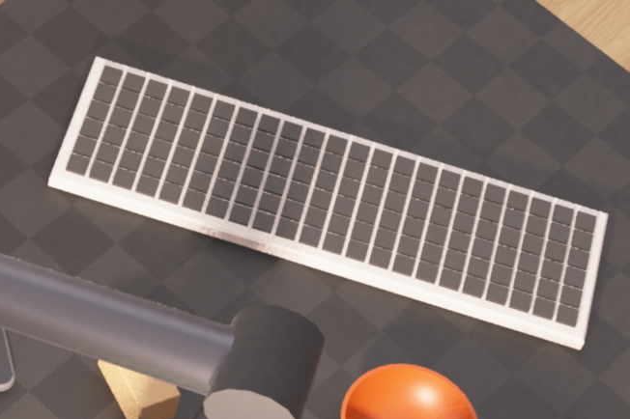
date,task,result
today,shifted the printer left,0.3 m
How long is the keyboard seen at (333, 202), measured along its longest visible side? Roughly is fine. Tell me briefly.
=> The overall length of the keyboard seen at (333, 202) works out to 0.4 m.
